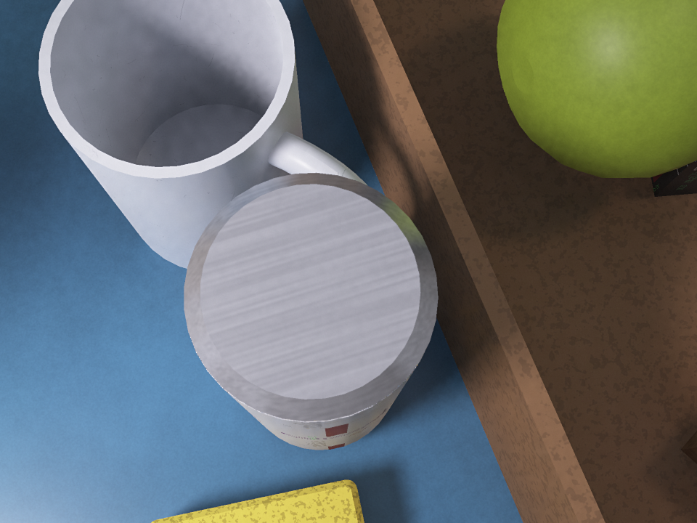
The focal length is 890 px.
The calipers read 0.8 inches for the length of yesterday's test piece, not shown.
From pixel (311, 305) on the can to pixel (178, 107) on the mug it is 6.6 inches.
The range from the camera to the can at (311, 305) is 7.1 inches.
